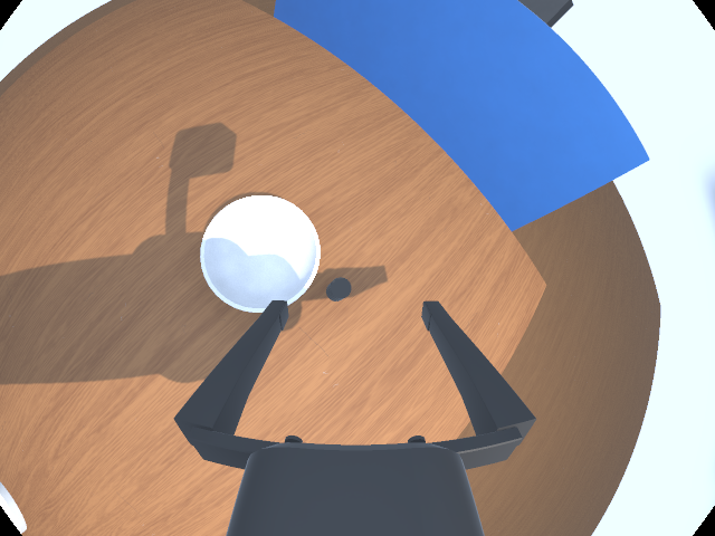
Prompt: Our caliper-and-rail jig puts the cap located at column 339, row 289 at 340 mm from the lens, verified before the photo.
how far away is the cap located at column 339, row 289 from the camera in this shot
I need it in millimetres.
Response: 340 mm

